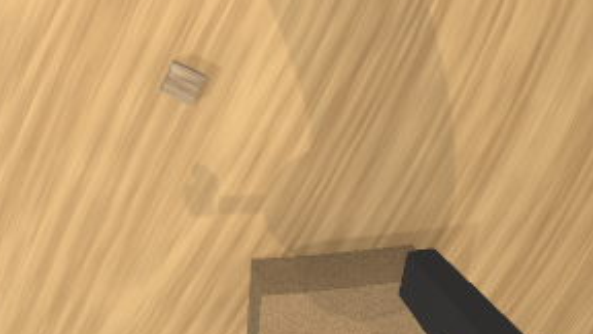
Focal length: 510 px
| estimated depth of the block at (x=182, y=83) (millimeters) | 310 |
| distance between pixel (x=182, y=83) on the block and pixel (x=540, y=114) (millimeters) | 298 |
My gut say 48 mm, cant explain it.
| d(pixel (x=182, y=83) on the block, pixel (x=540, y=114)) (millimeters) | 298 |
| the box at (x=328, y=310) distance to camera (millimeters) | 352 |
